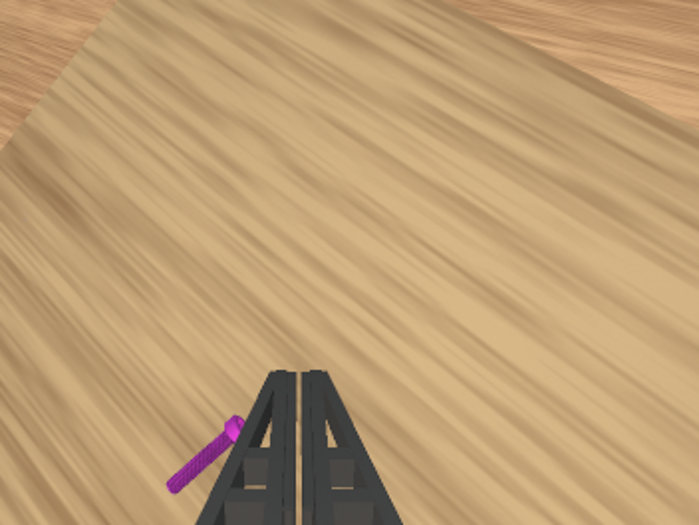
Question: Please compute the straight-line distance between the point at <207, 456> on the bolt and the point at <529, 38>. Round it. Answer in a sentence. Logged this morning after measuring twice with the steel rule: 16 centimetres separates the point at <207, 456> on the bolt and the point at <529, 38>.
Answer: You said it's 16 centimetres.

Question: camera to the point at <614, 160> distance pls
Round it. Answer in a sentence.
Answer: The camera is 14 centimetres from the point at <614, 160>.

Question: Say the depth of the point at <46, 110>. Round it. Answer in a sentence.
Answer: It's 18 centimetres away.

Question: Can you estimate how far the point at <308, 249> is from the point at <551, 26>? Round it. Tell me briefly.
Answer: 10 centimetres

